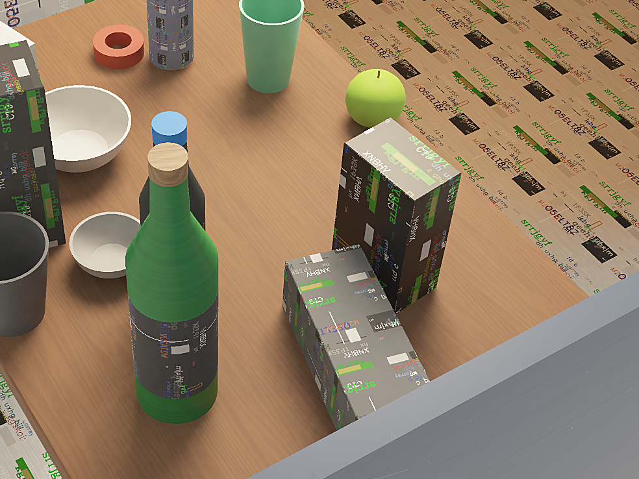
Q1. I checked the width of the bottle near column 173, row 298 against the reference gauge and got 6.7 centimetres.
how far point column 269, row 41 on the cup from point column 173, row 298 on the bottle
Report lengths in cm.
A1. 42.5 centimetres

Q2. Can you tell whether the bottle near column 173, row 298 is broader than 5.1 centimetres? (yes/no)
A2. yes

